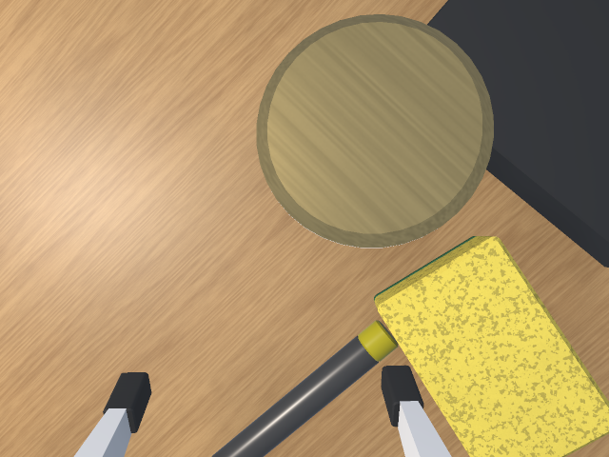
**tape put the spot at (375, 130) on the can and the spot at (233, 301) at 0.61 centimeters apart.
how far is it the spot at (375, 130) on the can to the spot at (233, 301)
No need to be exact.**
0.61 centimeters can't be right. It looks like about 16 centimeters.

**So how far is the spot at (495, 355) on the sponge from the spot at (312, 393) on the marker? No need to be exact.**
About 9 centimeters.

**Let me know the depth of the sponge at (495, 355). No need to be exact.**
About 21 centimeters.

